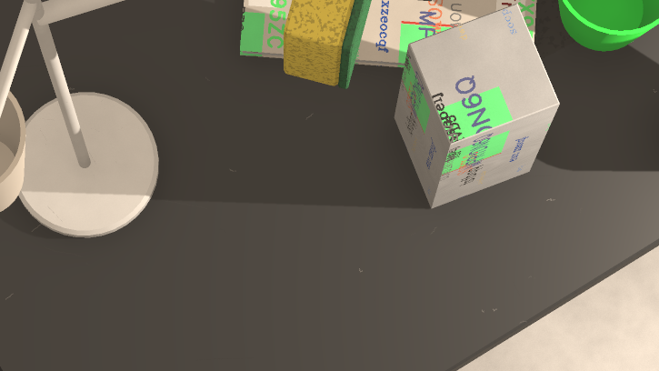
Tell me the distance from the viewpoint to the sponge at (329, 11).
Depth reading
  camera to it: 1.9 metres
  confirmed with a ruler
1.9 metres.

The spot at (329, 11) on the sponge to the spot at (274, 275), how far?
0.56 metres.

